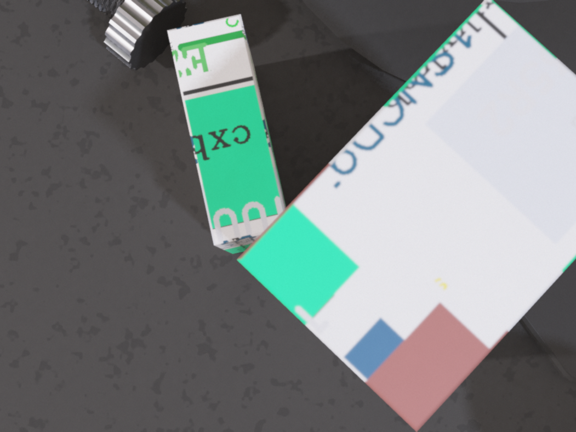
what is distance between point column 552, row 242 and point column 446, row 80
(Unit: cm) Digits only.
4.9
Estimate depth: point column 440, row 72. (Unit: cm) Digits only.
20.4
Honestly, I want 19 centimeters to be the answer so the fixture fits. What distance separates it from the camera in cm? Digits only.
20.4
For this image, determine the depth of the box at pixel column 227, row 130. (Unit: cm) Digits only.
29.7
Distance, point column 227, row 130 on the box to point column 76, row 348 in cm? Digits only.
13.4
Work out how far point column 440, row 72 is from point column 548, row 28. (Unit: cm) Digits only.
18.3
